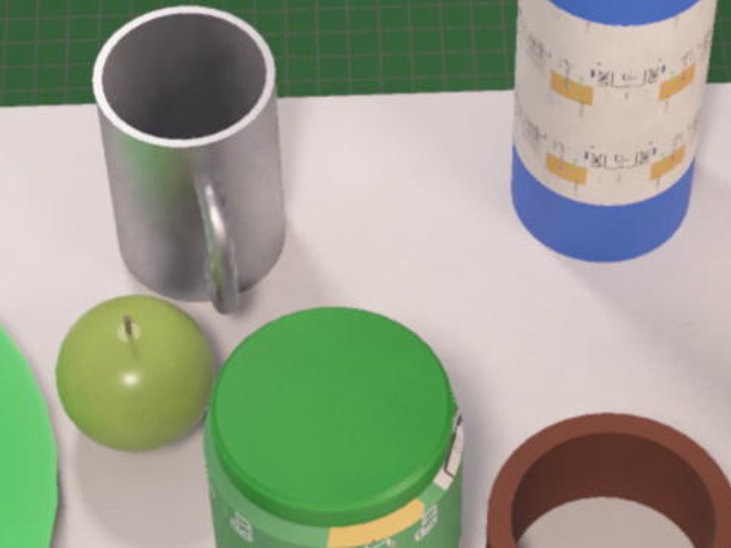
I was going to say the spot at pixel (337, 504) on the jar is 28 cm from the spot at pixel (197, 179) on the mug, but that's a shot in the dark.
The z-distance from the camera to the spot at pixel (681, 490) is 103.9 cm.
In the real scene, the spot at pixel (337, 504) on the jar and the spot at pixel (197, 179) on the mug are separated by 19.4 cm, point to point.
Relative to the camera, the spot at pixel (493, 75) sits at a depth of 199.3 cm.
